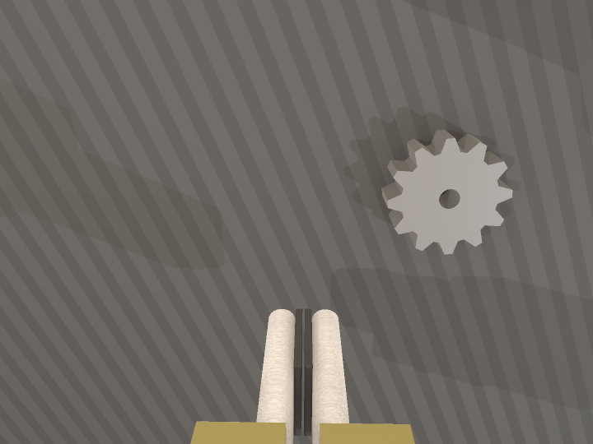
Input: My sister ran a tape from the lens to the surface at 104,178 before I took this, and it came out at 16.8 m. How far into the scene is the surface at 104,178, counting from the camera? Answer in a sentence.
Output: About 16.8 centimetres, going by the photo. Is 16.8 m a typo?
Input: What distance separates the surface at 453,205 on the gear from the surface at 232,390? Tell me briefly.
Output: approx 11.6 centimetres
